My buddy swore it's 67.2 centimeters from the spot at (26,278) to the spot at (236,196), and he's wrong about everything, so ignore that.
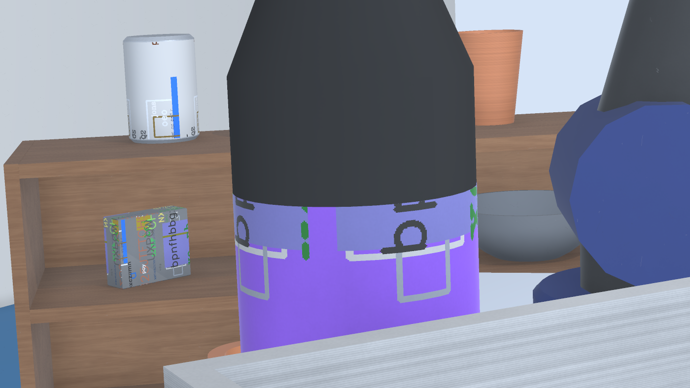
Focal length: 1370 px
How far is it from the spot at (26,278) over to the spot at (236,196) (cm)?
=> roughly 94.3 centimeters
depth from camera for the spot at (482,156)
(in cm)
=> roughly 156.5 centimeters
